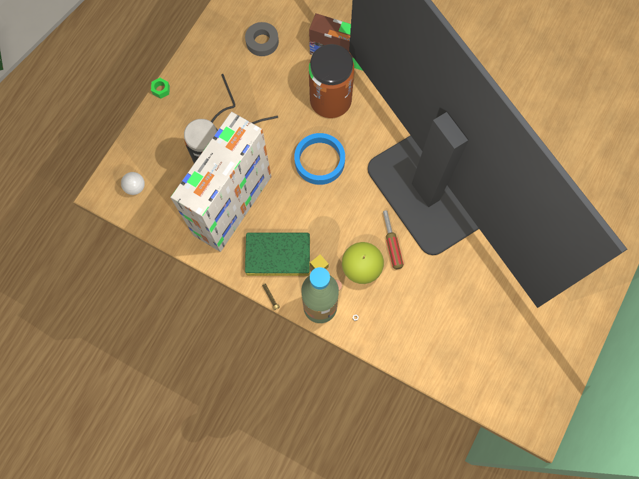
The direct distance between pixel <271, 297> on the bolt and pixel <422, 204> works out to 0.3 m.
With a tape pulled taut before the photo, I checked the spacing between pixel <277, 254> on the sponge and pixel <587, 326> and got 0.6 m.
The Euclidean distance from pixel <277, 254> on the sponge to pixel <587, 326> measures 0.6 m.
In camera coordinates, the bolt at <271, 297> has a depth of 1.4 m.
